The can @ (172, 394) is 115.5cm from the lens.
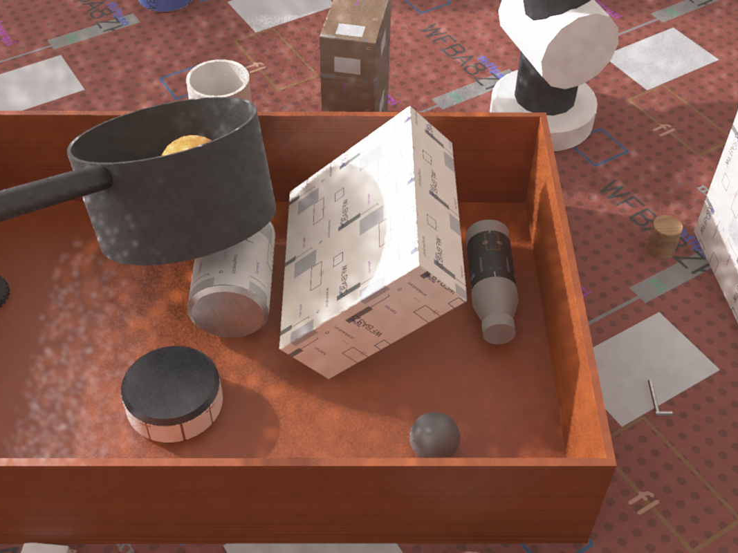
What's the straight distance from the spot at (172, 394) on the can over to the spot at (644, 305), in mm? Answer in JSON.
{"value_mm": 631}
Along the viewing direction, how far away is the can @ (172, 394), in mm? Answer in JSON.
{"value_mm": 1155}
